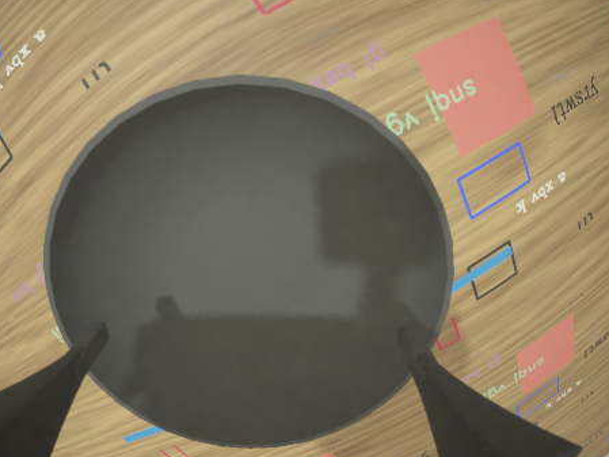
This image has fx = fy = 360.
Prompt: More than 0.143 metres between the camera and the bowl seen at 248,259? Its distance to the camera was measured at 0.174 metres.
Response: Yep

